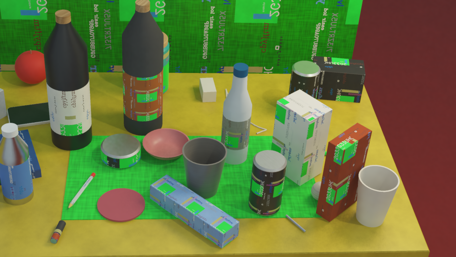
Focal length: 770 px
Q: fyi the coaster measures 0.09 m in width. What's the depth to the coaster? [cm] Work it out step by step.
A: True size = 9.0 cm (as stated)
Edges: (97, 205), (145, 205)
Apparent size = 145 - 97 = 48 px
Depth = focal length * true size / apparent size = 770 * 9.0 / 48 = 144.4 cm
